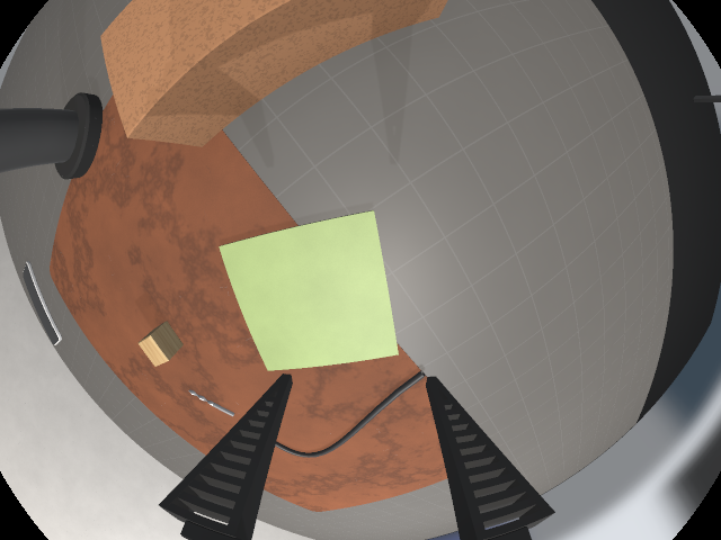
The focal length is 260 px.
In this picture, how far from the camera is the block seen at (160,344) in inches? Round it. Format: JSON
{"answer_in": 7}
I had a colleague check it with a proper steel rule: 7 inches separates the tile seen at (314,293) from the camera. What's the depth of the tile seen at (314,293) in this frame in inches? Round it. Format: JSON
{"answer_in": 7}
